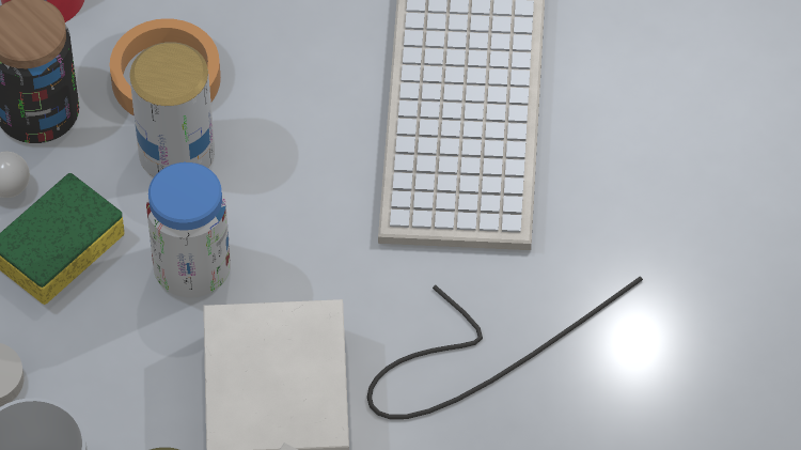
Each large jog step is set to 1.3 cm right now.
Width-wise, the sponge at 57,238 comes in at 7 cm.
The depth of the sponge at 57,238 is 345 cm.
